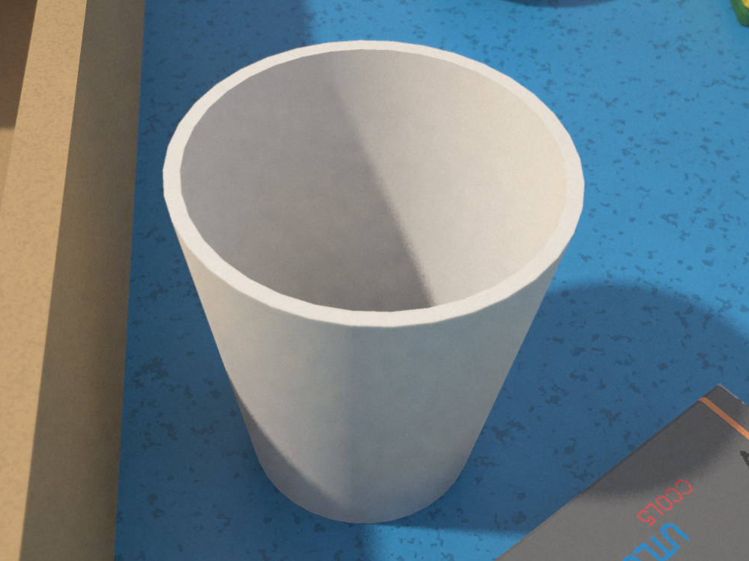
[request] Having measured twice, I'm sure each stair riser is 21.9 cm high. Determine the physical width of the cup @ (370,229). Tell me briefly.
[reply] The cup @ (370,229) has a width of 7.2 cm.
